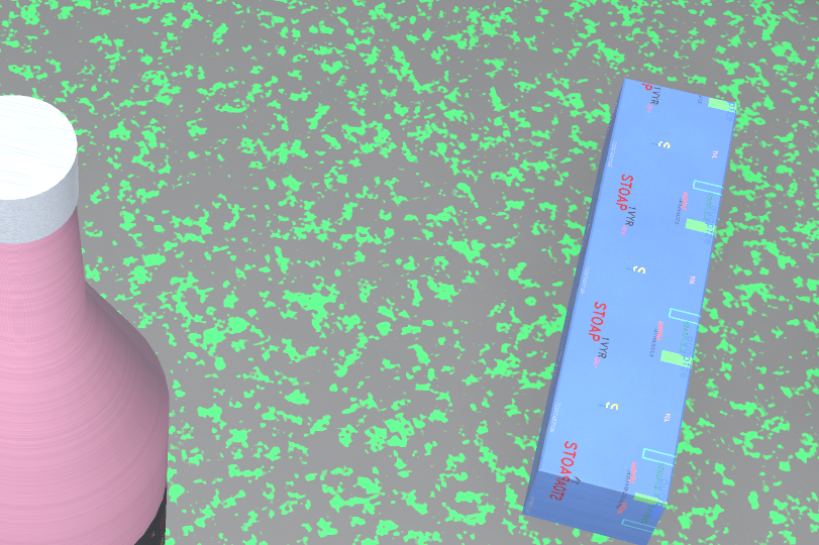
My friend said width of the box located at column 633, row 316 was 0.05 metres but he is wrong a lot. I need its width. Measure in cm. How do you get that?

Distance ≈ 72.8 cm
Edges: (569, 297), (697, 326)
Apparent span = √((697 − 569)² + (326 − 297)²) = 131 px
Focal length ≈ 1930 px
Physical span = distance × apparent span ÷ focal length = 72.8 × 131 ÷ 1930 = 4.9 cm
